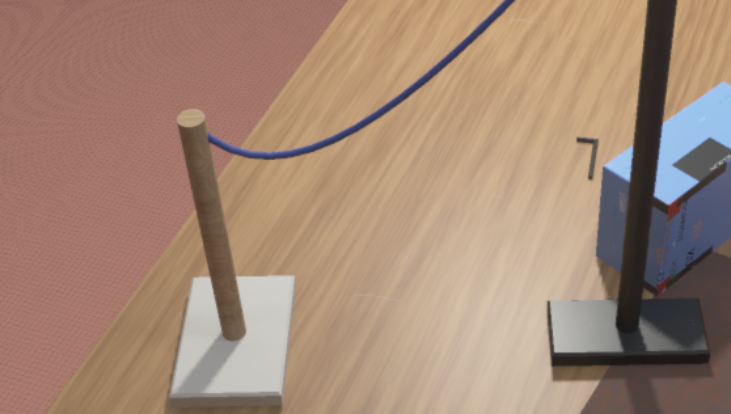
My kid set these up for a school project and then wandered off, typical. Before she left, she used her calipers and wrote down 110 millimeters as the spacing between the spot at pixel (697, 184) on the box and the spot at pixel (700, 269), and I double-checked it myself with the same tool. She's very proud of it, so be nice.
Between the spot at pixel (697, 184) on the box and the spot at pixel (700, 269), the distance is 110 millimeters.
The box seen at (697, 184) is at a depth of 1047 millimeters.
